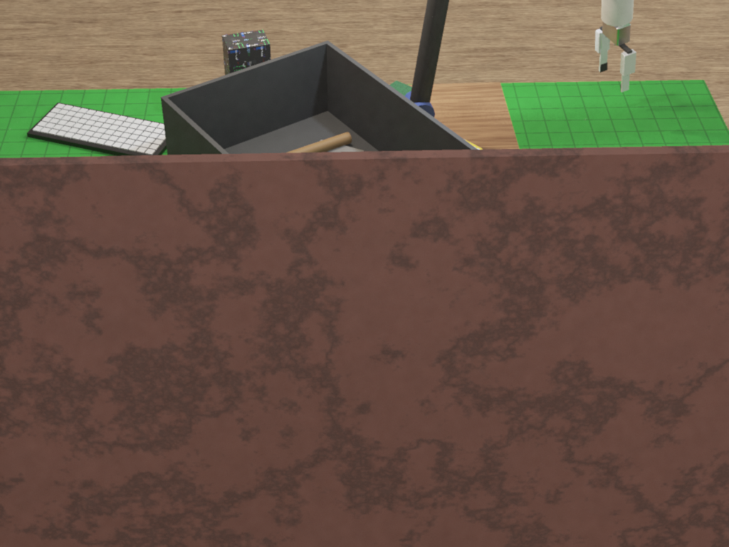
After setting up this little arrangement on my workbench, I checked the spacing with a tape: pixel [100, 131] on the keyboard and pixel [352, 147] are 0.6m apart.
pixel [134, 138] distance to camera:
2.9m
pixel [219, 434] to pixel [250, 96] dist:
0.8m
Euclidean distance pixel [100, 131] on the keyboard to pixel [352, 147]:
0.6m
